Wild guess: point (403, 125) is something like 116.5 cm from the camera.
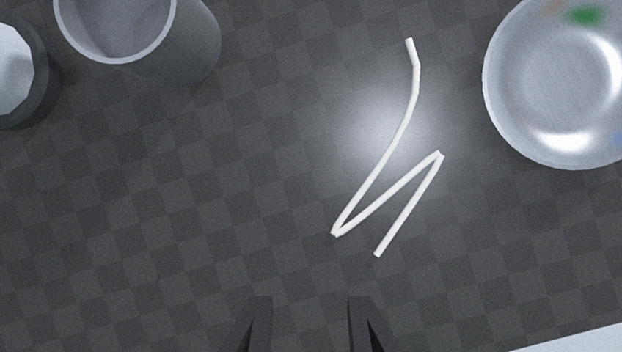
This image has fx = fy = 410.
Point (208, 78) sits 30.8 cm from the camera.
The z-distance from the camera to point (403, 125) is 29.5 cm.
